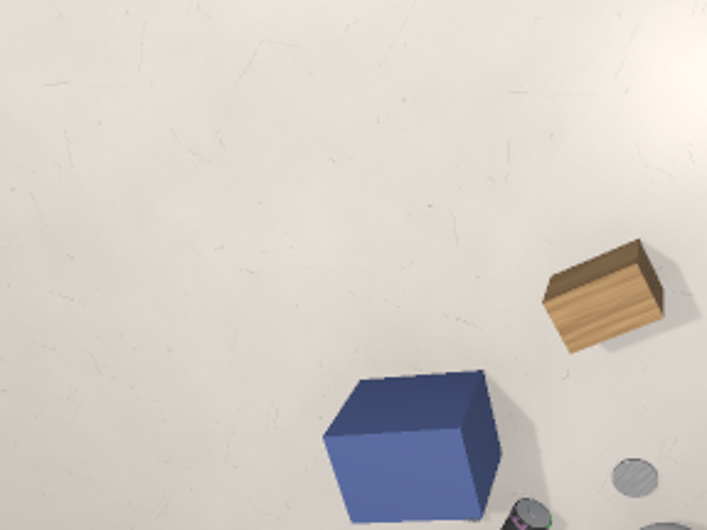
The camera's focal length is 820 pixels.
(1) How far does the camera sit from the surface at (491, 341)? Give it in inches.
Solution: 12.9 inches
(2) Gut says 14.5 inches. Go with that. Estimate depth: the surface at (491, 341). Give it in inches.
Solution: 12.9 inches
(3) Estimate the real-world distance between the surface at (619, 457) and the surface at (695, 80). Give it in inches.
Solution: 6.2 inches
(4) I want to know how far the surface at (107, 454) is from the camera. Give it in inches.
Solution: 16.6 inches
